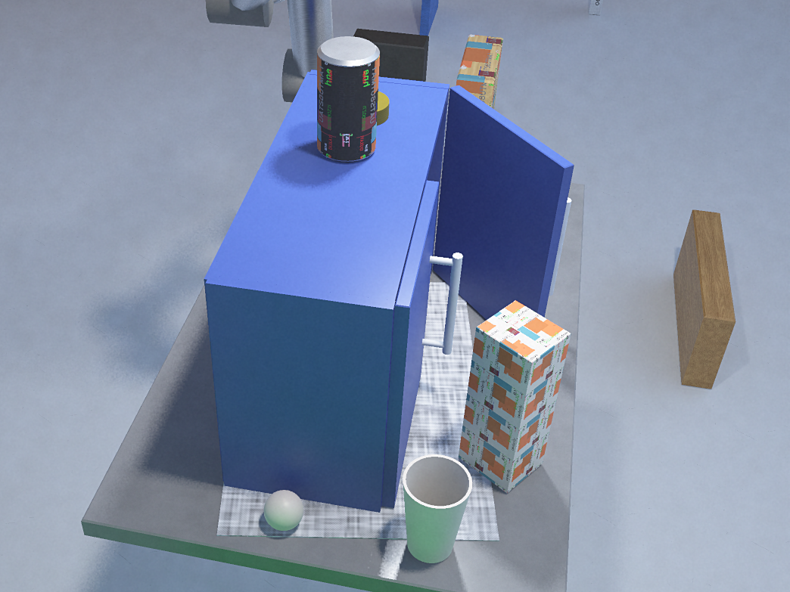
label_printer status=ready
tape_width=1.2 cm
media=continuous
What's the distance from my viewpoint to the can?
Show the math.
Real span ≈ 13.3 cm
Edge pixels: (348, 36), (348, 162)
Span in pixels = 162 - 36 = 126 px
Focal length ≈ 980 px
Distance from the camera = focal length · real span / span in pixels = 980 · 13.3 / 126 = 103.4 cm
